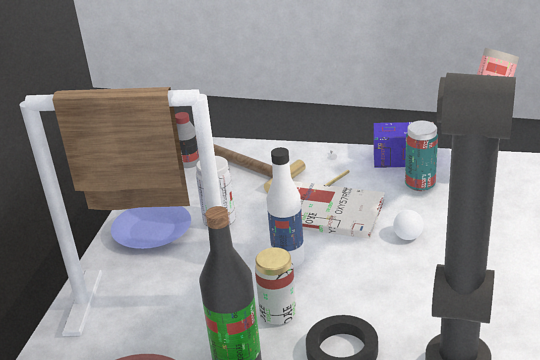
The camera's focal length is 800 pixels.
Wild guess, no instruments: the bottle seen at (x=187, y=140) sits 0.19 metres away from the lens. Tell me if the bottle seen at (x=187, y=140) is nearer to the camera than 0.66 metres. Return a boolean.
False
